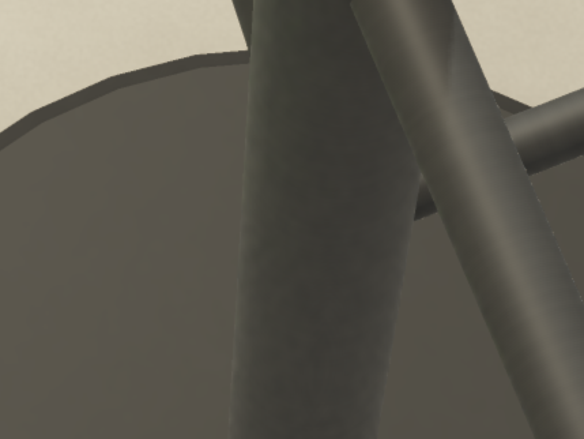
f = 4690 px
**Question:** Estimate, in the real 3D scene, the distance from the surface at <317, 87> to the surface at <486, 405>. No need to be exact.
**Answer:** 18 centimeters

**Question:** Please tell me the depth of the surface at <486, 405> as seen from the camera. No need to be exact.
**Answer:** 59 centimeters

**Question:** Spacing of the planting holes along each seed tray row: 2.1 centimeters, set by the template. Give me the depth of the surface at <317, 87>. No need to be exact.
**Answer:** 41 centimeters

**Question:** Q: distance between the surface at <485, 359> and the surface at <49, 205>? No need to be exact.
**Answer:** 6 centimeters

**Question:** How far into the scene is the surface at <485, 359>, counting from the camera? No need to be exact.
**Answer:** 59 centimeters

